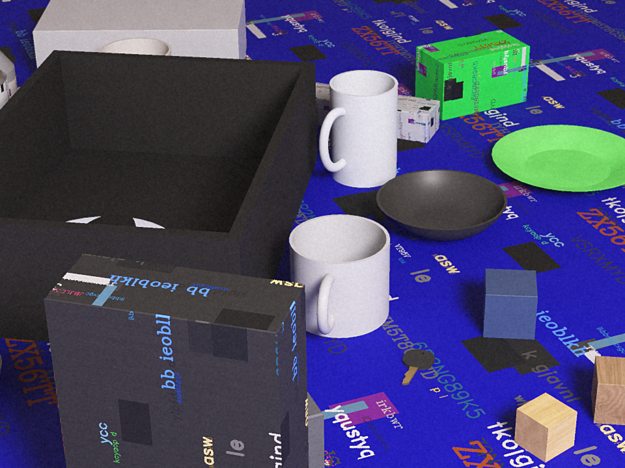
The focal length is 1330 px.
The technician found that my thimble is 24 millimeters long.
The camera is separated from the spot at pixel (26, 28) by 1913 millimeters.
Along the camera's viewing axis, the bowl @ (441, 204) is 1416 millimeters out.
